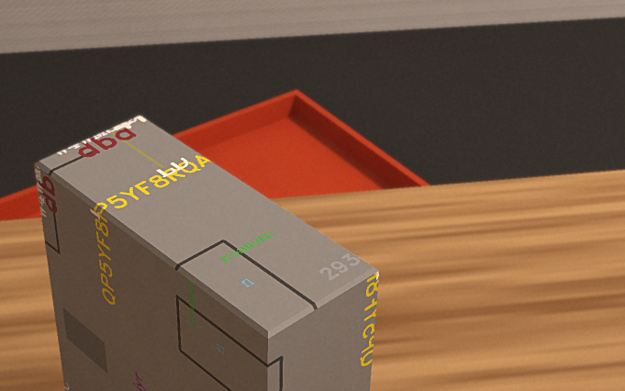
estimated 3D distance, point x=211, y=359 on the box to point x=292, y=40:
76.8 cm.
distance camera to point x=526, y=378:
33.5 cm.
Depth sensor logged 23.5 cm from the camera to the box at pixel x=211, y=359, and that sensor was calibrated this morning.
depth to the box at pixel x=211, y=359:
23.5 cm.
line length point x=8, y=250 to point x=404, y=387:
13 cm.
